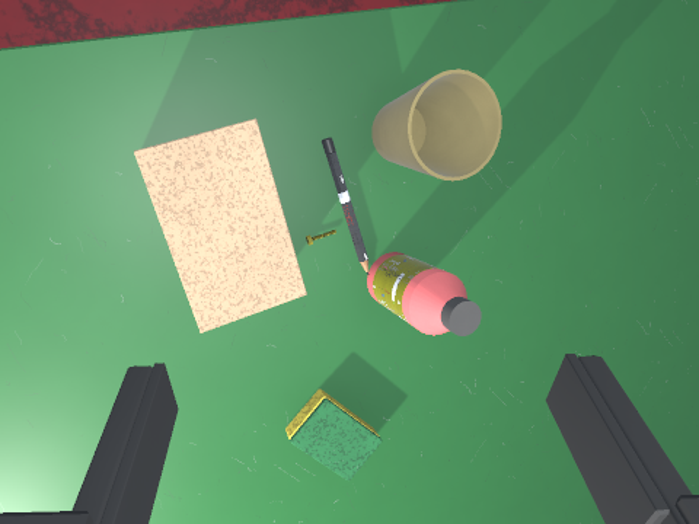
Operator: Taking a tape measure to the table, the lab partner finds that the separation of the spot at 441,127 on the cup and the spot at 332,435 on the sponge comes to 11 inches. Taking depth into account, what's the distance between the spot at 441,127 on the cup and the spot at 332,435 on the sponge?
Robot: 11 inches.
